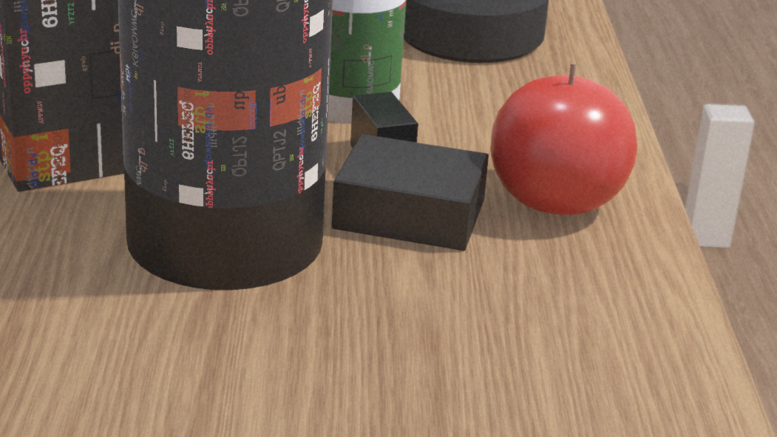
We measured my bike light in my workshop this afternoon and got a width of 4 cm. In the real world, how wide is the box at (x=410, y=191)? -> About 6.9 cm
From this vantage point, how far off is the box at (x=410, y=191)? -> About 64.4 cm
